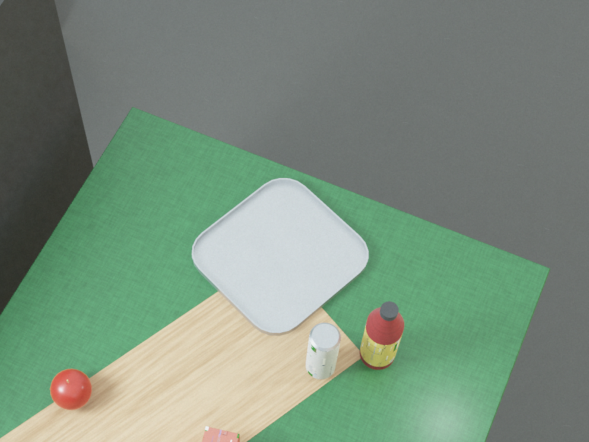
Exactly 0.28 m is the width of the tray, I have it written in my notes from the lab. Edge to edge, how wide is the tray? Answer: It's 0.28 m, as stated.
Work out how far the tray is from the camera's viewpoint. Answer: The depth is 2.01 m.
